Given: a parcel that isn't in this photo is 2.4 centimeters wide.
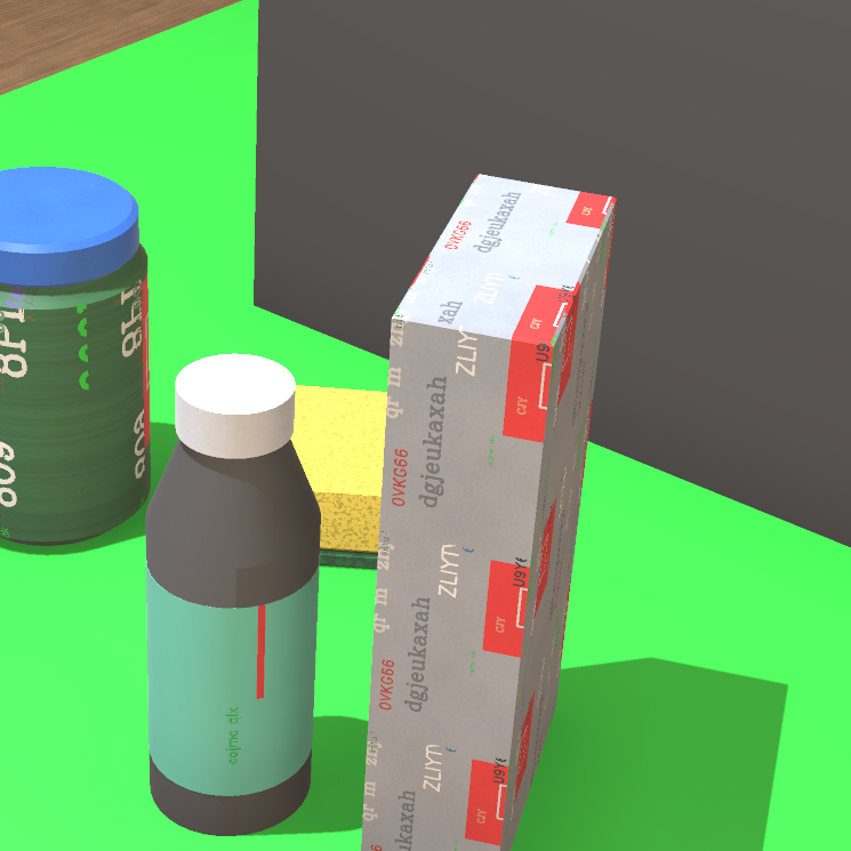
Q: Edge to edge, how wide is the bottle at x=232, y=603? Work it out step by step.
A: Depth ~ 50.9 cm
Opposite edges: (146, 595), (318, 595)
Apparent size = 318 - 146 = 172 px
Focal length ~ 1930 px
True size = depth * apparent size / focal length = 50.9 * 172 / 1930 = 4.5 cm
